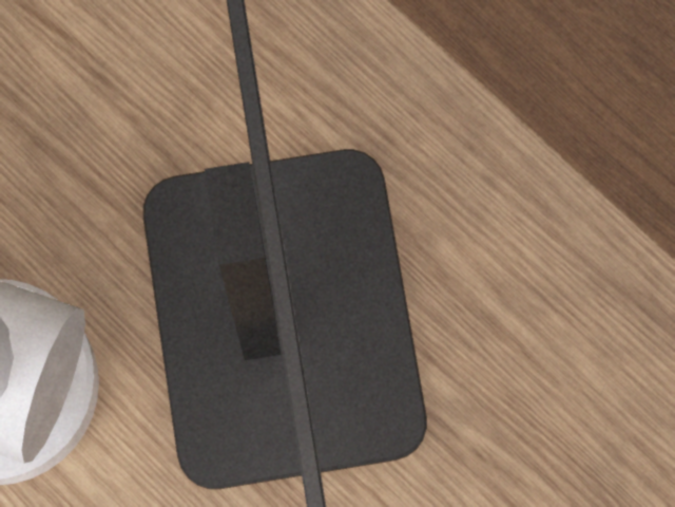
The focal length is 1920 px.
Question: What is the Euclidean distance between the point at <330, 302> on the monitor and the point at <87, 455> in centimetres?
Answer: 19 cm

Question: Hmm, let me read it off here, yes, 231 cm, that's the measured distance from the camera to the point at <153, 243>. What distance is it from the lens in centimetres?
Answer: 231 cm

